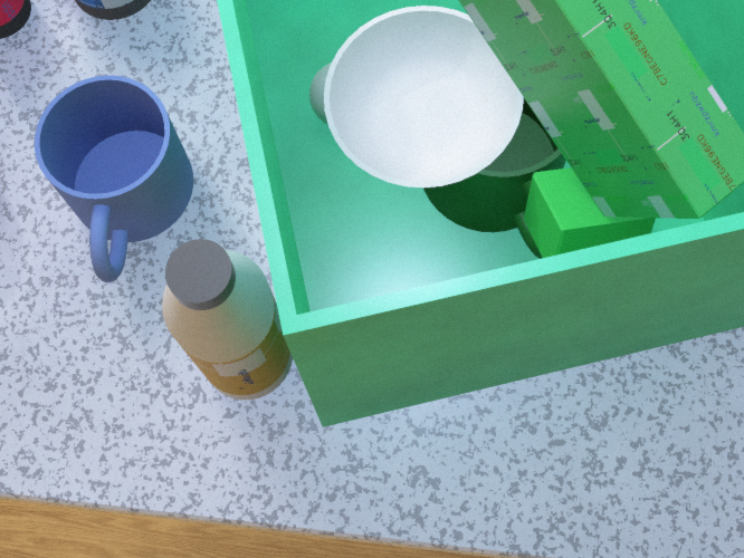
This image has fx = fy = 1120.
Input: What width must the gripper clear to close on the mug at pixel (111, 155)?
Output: I'd say 71 millimetres.
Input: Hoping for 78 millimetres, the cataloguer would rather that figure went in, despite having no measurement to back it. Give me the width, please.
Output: Approximately 71 millimetres.
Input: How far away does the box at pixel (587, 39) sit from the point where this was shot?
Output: I'd estimate 461 millimetres.
